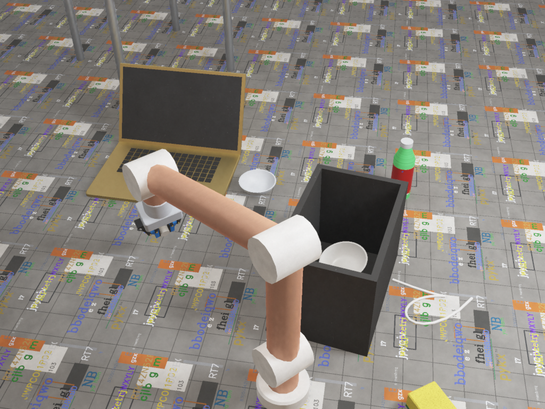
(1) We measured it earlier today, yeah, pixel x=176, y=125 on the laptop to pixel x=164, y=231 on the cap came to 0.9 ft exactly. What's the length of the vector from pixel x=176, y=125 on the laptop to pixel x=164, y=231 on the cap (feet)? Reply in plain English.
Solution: Going straight from pixel x=176, y=125 on the laptop to pixel x=164, y=231 on the cap covers 0.9 ft.
